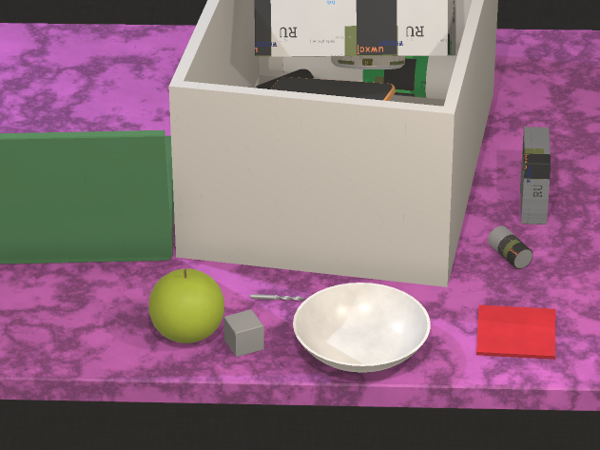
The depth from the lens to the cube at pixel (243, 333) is 2.42 m.
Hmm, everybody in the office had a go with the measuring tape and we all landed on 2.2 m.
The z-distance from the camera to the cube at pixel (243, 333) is 2.2 m.
